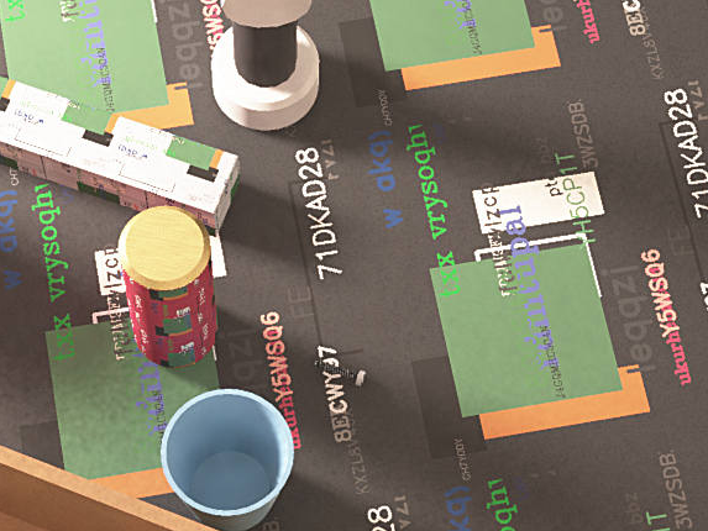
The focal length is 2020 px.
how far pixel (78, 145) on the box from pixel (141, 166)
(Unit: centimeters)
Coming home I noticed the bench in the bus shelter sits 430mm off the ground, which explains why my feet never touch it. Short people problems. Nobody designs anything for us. 4.3
